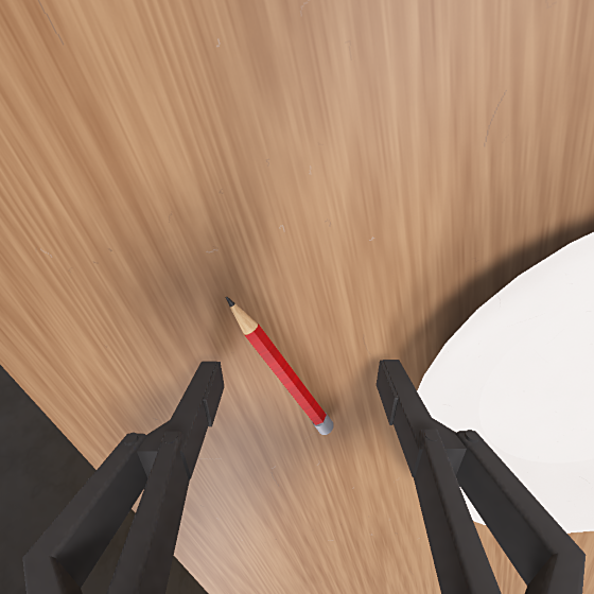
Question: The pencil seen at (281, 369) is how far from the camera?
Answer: Approximately 15 centimeters.

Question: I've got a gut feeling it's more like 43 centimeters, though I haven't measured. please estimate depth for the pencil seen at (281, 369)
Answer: That's 15 centimeters.

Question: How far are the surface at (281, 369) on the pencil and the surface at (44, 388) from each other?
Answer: approx 14.7 centimeters

